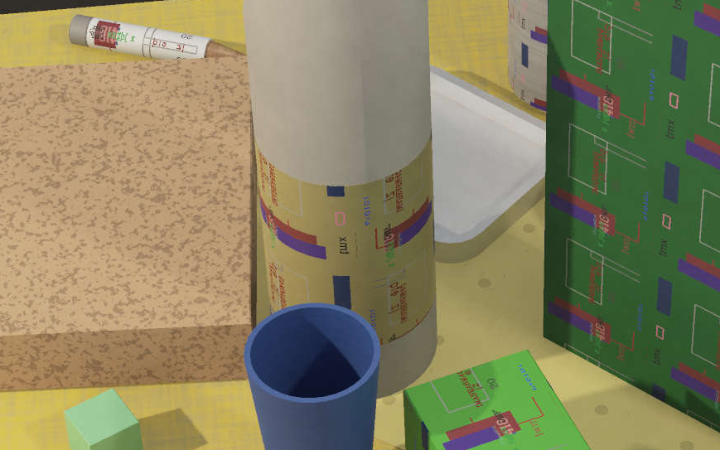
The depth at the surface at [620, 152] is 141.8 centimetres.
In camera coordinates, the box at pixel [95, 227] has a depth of 158.3 centimetres.
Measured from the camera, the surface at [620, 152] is 141.8 centimetres away.
